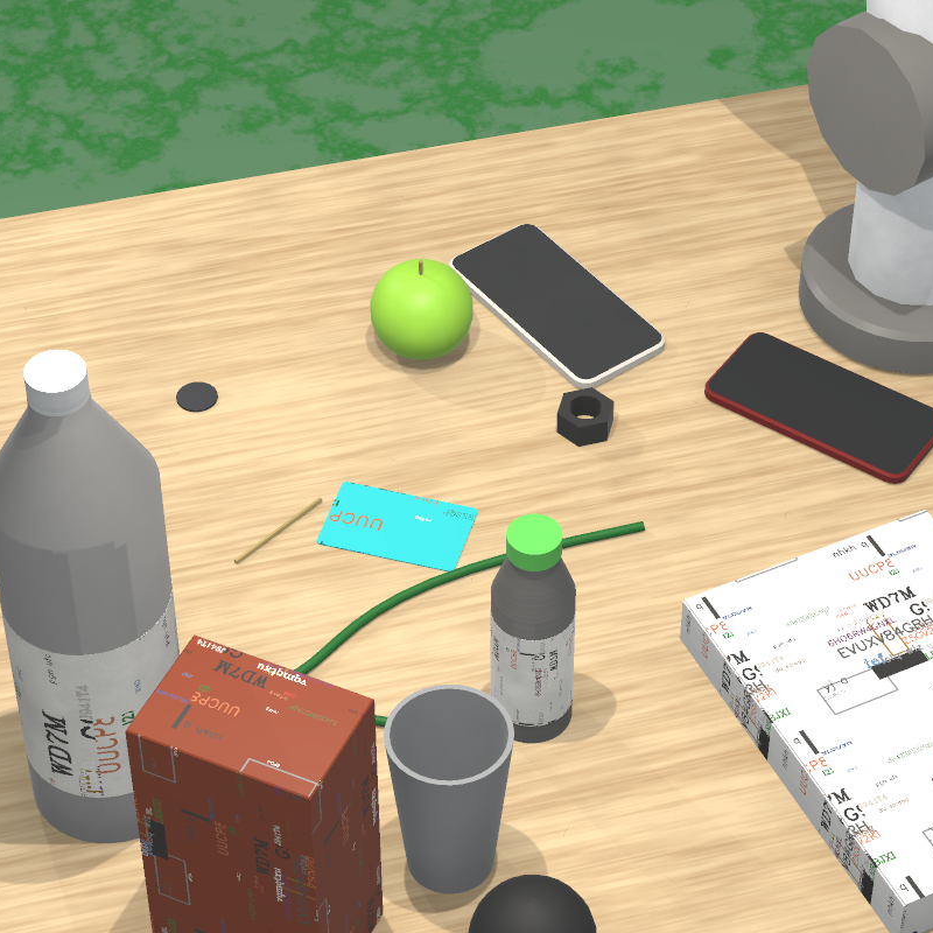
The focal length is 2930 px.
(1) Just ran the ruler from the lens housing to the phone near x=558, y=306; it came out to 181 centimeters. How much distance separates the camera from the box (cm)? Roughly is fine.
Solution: About 135 centimeters
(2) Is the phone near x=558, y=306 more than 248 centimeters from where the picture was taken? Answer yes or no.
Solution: No
